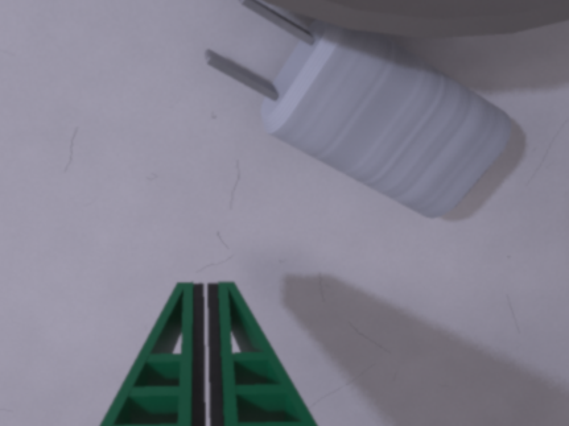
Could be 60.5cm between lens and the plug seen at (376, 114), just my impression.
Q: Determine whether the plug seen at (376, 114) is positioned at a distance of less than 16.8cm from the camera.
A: Yes
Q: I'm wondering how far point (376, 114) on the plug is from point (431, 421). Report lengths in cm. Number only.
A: 11.4
